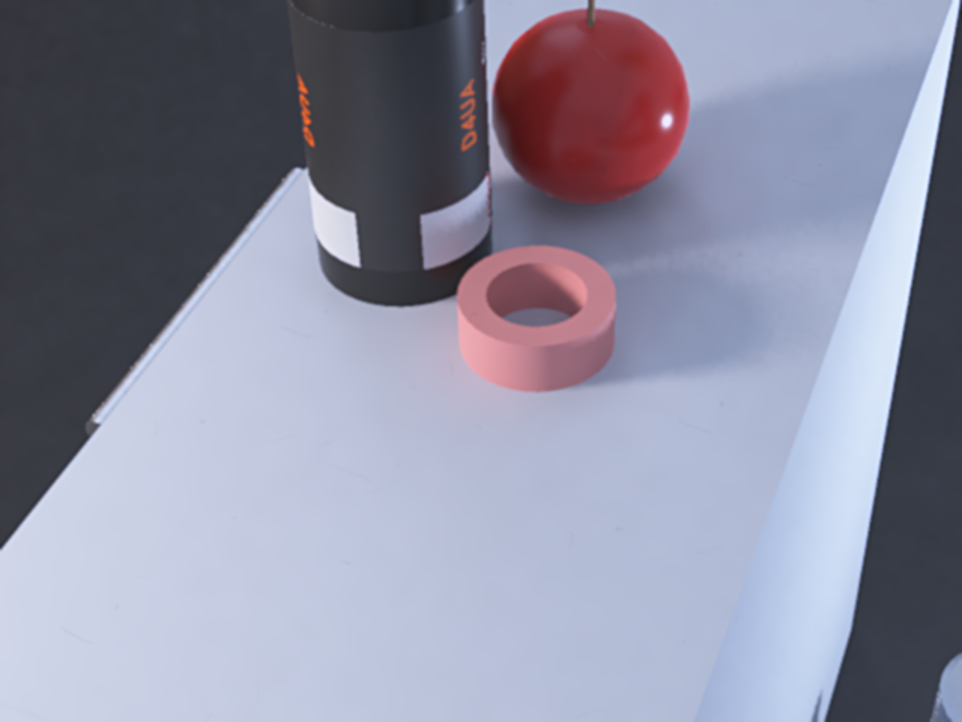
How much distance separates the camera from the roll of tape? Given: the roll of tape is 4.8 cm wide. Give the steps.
True size ≈ 4.8 cm (as stated)
Edge pixels: (459, 318), (614, 318)
Size in pixels = 614 - 459 = 155 px
Focal length ≈ 1690 px
Distance = focal length · true size / size in pixels = 1690 · 4.8 / 155 = 52.3 cm
